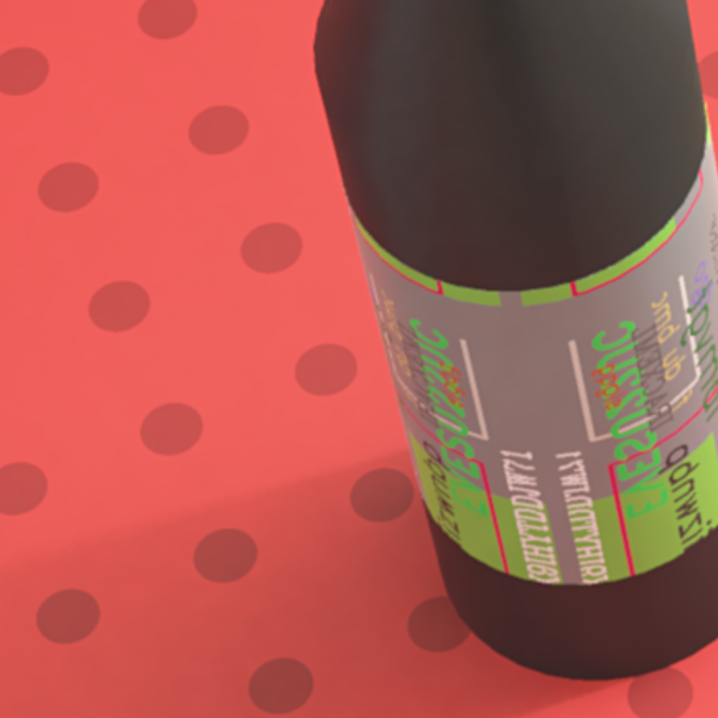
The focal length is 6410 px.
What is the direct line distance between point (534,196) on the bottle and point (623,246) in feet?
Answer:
0.1 ft.
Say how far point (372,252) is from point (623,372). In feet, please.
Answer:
0.2 ft.
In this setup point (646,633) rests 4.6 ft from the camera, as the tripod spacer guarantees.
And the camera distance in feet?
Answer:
4.6 ft.
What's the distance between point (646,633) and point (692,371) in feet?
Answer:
0.3 ft.
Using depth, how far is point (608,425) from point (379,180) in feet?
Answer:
0.3 ft.
